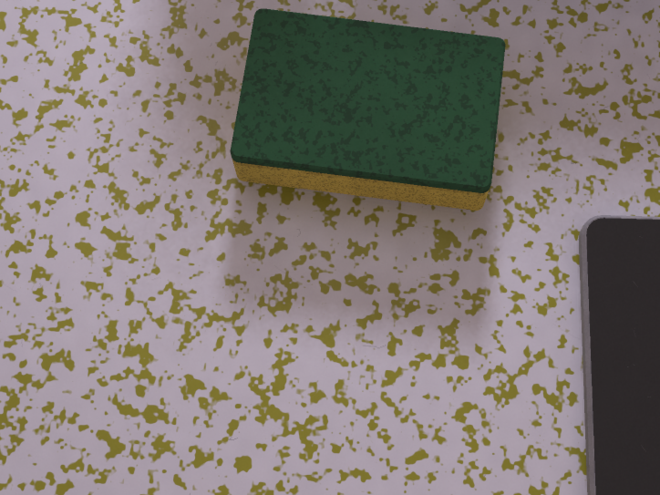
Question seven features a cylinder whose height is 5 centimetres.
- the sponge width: 7.8 centimetres
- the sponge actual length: 11.2 centimetres
